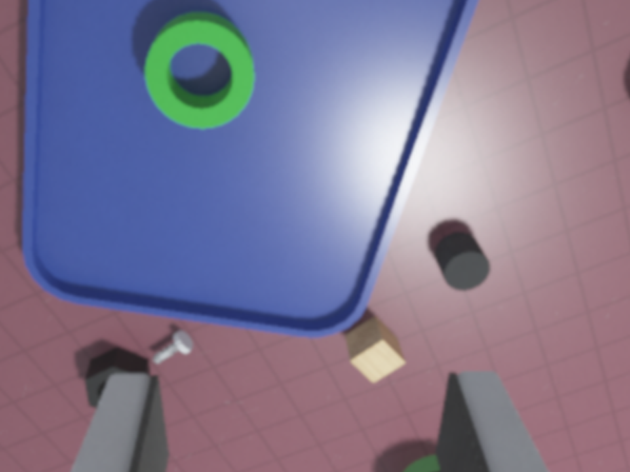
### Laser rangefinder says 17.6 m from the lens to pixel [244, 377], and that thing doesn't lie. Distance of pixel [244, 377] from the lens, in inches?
About 17.6 inches, going by the photo. Is 17.6 m a typo?

